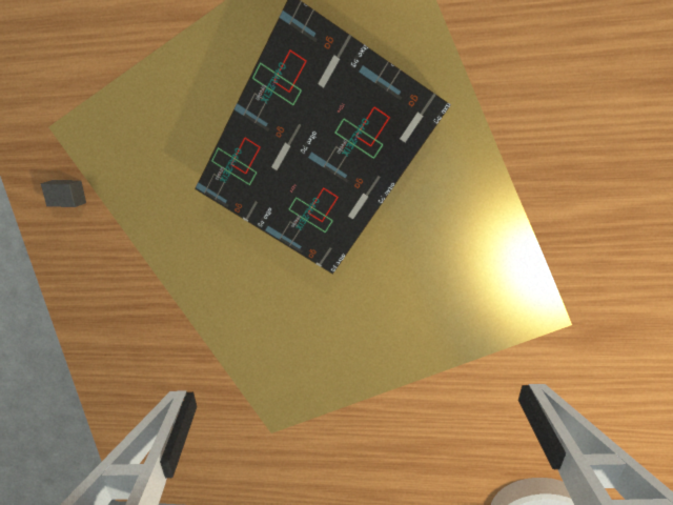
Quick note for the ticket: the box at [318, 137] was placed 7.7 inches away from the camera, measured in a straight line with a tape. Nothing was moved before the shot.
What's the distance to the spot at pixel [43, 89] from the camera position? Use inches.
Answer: 8.9 inches.
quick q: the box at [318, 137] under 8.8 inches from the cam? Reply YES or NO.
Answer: YES
